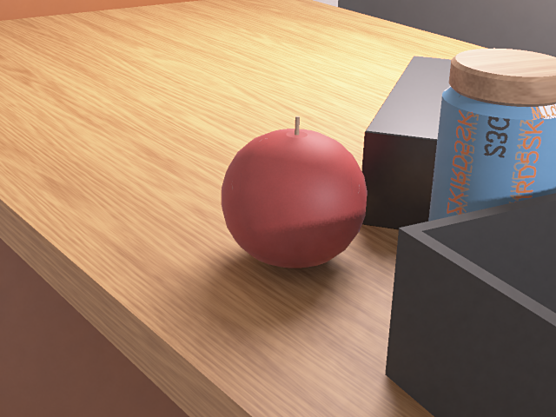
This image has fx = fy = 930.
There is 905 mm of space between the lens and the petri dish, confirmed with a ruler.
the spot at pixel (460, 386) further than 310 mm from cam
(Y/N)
Y.

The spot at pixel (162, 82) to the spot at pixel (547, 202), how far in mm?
508

